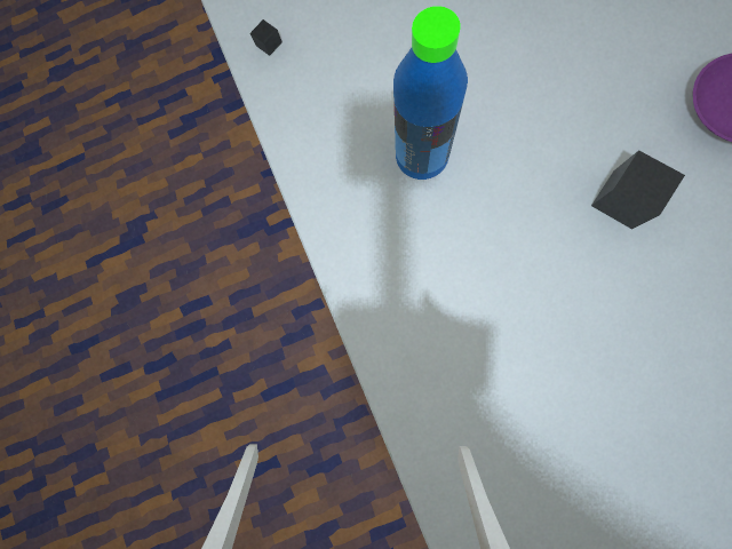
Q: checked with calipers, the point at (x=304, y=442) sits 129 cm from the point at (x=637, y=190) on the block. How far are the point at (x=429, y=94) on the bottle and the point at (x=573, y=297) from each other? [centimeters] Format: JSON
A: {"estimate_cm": 28}
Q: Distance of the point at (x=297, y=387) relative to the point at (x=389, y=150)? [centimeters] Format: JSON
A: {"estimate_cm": 112}
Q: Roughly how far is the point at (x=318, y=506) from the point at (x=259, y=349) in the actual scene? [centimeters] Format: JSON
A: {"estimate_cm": 57}
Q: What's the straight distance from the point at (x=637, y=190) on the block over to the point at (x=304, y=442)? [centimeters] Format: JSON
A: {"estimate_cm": 129}
